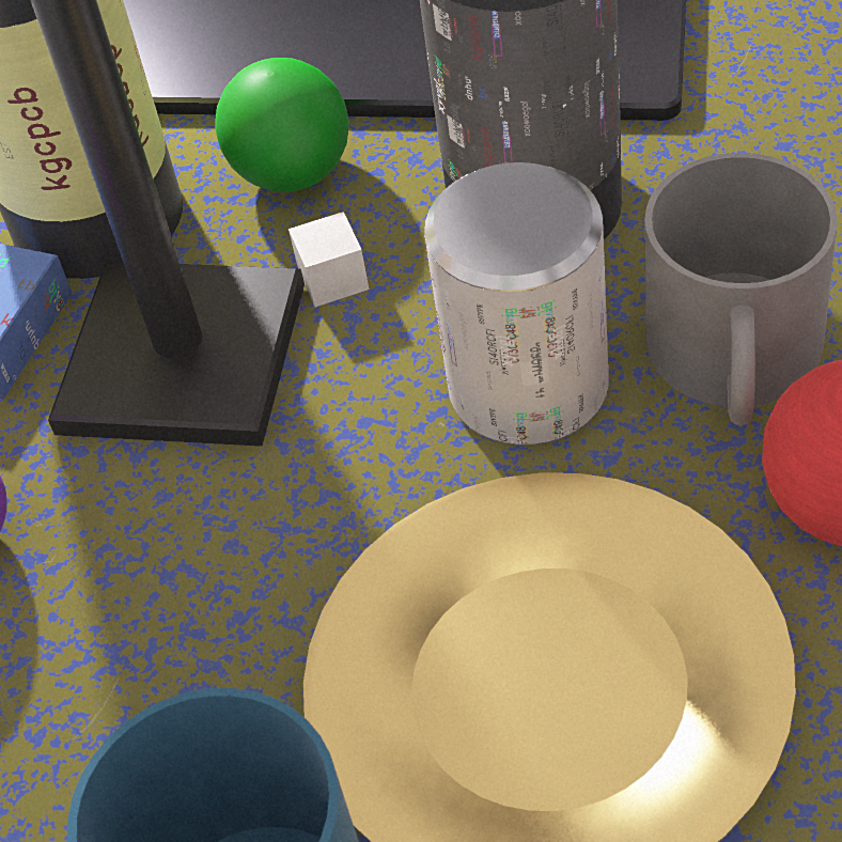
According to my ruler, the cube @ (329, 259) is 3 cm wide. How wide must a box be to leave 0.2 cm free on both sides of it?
3.4 cm.
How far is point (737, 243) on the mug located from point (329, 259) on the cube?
19.1 cm.
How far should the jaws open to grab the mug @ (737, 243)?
7.9 cm.
